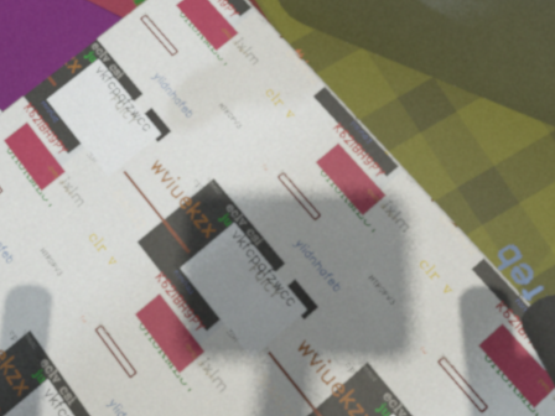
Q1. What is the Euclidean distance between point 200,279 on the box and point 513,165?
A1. It comes to 161 mm.

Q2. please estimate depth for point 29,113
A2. It's roughly 154 mm from the lens.

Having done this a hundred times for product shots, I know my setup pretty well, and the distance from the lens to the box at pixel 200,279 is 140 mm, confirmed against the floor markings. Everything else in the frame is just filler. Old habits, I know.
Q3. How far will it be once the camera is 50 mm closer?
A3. Going by the figure you gave, it's 90 mm.

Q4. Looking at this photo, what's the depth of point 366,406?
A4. 133 mm.

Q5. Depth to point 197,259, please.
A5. The depth is 141 mm.

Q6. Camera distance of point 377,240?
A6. 139 mm from the camera.

